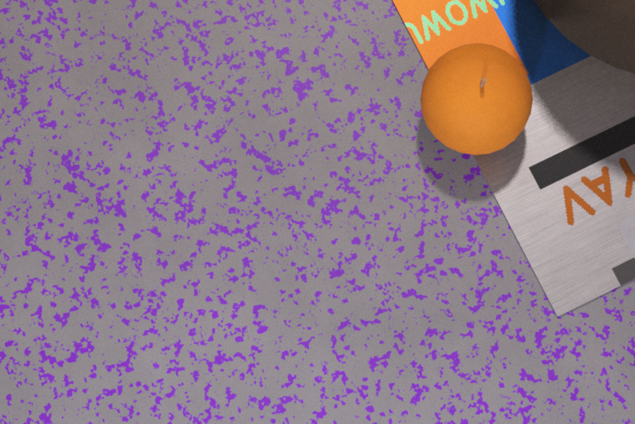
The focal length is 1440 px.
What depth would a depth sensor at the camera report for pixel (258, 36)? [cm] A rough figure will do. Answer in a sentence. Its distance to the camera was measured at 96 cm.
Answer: The camera is 96 cm from pixel (258, 36).
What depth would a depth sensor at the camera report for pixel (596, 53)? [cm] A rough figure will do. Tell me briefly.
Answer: 95 cm.
